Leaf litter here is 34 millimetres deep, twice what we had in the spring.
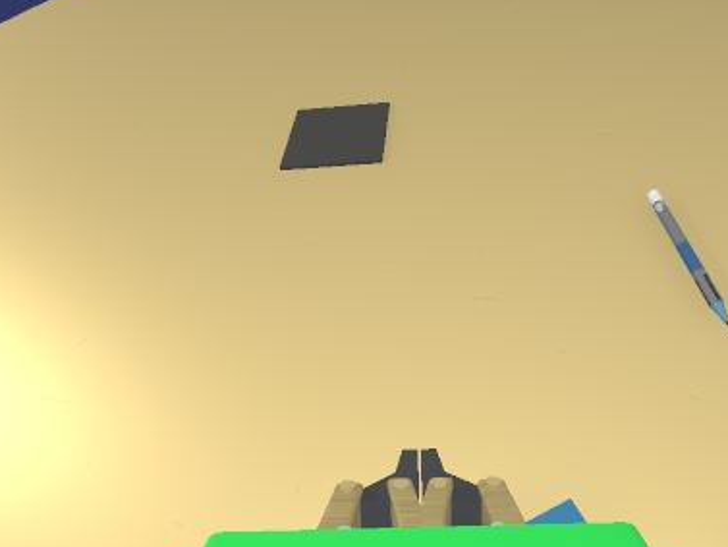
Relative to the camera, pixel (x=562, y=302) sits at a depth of 269 millimetres.
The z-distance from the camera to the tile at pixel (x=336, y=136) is 413 millimetres.
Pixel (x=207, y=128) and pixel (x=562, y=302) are 333 millimetres apart.
